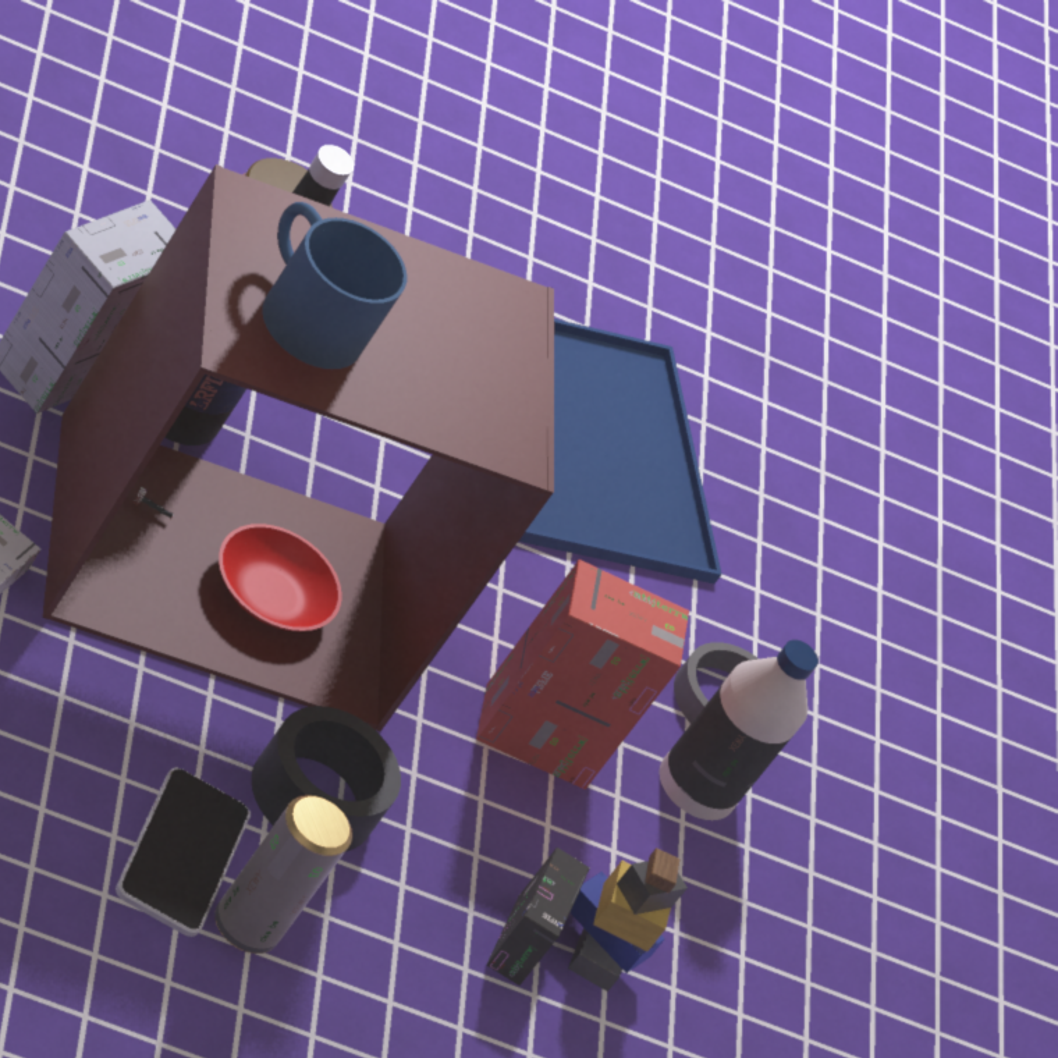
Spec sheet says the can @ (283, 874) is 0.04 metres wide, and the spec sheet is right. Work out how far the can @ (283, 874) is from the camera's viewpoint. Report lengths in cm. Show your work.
Physical size ~ 4.0 cm (as stated)
Opposite edges: (253, 853), (312, 895)
Apparent size = sqrt((312 - 253)**2 + (895 - 853)**2) = 72 px
Focal length ~ 5150 px
Depth = focal length * physical size / apparent size = 5150 * 4.0 / 72 = 286.1 cm
